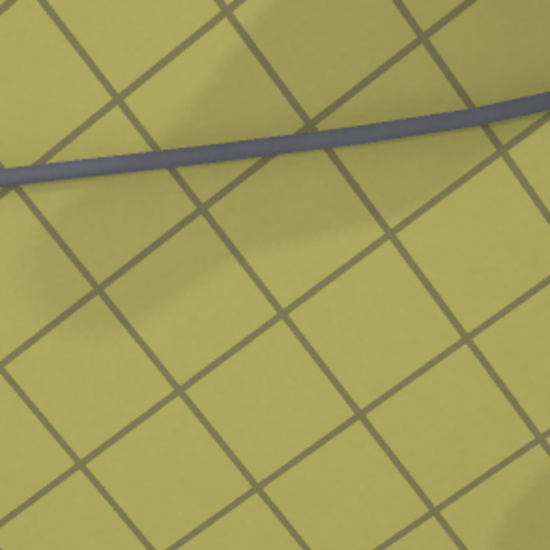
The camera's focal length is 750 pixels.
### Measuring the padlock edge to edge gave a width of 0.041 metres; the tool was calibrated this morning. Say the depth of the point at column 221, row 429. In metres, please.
0.216 metres.

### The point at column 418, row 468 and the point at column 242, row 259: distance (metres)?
0.08 metres.

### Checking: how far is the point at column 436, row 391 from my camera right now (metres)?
0.217 metres.

